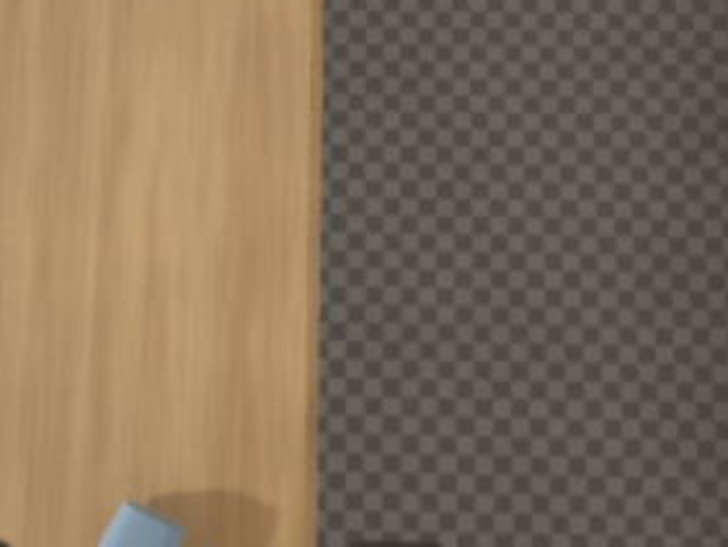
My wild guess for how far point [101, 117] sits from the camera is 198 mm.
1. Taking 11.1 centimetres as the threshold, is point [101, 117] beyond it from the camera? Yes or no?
Yes.
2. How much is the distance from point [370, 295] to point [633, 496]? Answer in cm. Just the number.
23.5
